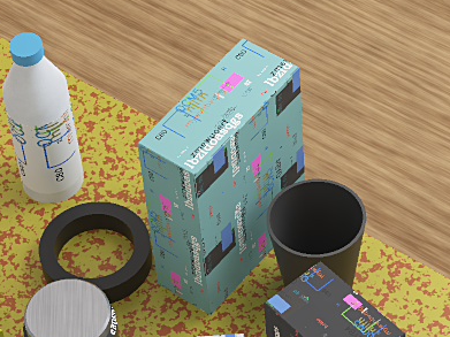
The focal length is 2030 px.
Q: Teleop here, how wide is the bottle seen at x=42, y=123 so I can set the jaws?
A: 0.06 m
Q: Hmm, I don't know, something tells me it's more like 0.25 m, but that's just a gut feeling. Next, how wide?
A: 0.06 m
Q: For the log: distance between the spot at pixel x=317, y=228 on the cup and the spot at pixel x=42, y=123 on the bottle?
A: 0.27 m
